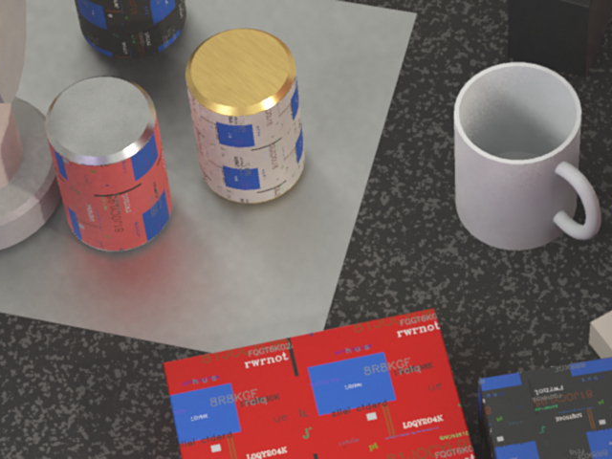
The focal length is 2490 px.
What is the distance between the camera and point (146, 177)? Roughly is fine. Estimated at 1.7 m.
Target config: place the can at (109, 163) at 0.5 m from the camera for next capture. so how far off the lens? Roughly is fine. 1.6 m from the camera.
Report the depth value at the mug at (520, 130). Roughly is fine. About 1.7 m.
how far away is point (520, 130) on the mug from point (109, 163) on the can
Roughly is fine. The distance is about 0.3 m.
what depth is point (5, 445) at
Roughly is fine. It's roughly 1.6 m from the lens.
